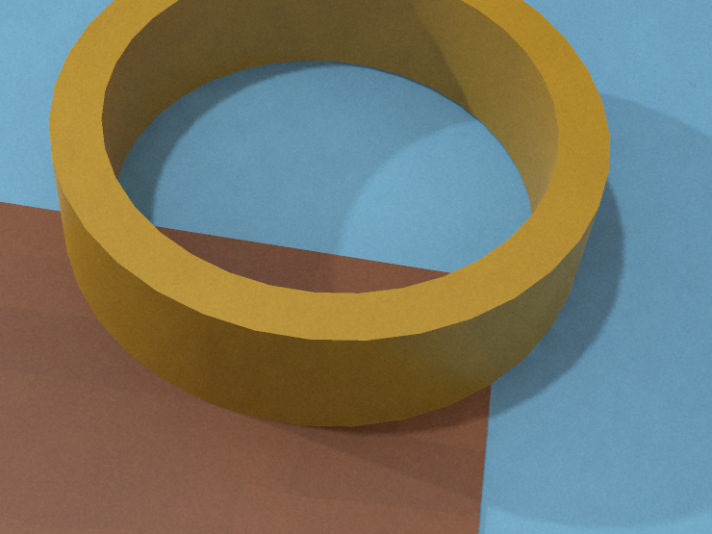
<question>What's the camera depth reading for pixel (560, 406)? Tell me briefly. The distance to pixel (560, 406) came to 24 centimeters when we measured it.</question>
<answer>Based on your figure, 24 centimeters.</answer>
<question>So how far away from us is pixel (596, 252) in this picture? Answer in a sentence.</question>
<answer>The depth is 26.4 centimeters.</answer>
